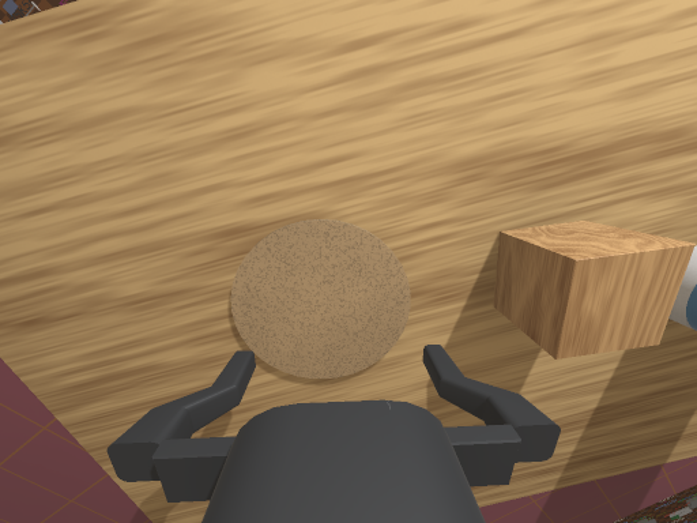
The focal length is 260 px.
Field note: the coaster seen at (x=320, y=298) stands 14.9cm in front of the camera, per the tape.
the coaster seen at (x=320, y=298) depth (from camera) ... 14.9cm
